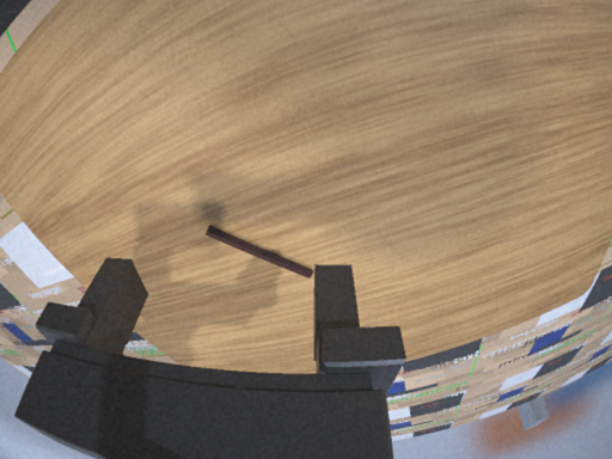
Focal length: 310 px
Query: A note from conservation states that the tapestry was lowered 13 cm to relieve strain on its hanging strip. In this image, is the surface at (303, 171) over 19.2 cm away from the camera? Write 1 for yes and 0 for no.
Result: 0
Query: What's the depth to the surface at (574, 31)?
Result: approximately 10.1 cm
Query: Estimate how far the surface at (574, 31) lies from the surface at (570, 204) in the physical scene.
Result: approximately 13.3 cm
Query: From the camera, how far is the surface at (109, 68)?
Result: approximately 12.1 cm
